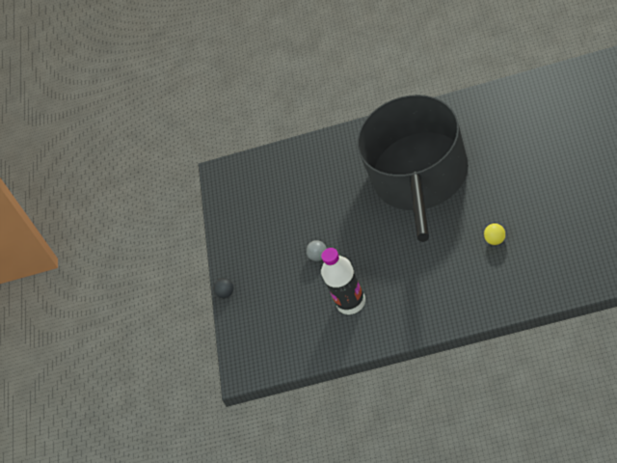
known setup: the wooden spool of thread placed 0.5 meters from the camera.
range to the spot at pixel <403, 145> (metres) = 3
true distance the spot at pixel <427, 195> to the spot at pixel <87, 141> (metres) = 1.9
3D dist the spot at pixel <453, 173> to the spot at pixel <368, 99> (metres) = 1.5
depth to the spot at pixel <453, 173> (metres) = 2.8
